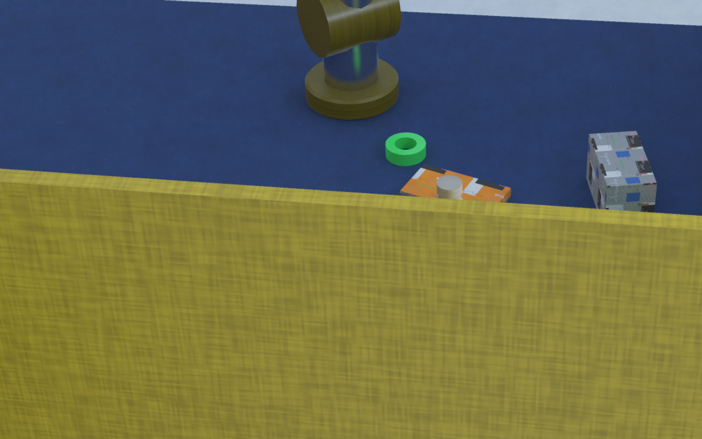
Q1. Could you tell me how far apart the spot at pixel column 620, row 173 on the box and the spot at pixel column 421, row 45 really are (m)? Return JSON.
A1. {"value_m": 0.54}

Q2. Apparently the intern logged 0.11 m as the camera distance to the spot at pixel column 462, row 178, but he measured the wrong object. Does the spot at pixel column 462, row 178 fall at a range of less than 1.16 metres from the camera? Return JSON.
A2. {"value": false}

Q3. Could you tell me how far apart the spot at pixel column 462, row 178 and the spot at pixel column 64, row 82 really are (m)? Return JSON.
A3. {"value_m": 0.68}

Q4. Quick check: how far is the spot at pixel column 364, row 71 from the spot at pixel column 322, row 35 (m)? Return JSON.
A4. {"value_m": 0.09}

